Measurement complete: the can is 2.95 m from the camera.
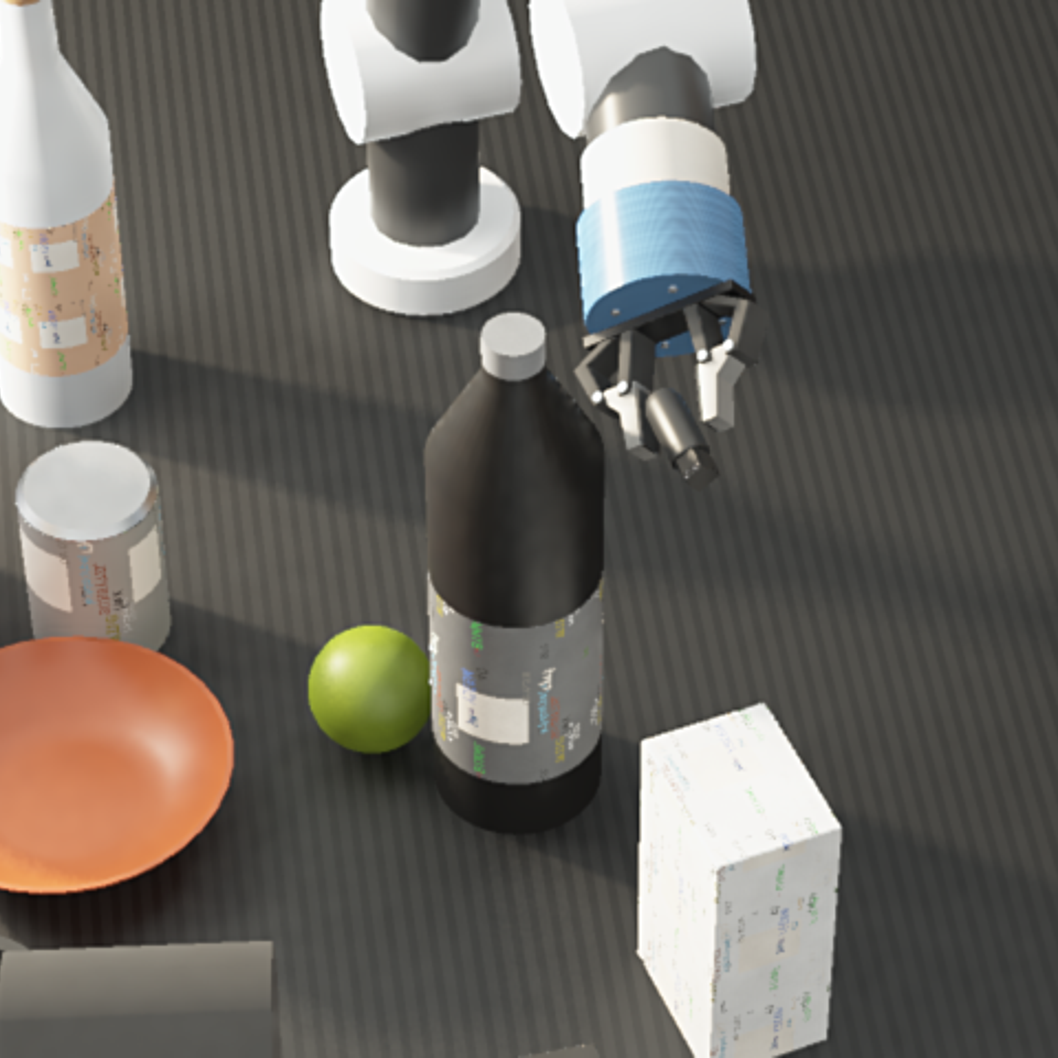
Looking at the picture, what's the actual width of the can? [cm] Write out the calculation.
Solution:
Depth = 295.0 cm, as given
Edge pixels: (26, 555), (162, 543)
Size in the image = √((162 − 26)² + (555 − 543)²) = 137 px
Focal length ≈ 4250 px
Real size = depth × size in the image ÷ focal length = 295.0 × 137 ÷ 4250 = 9.5 cm
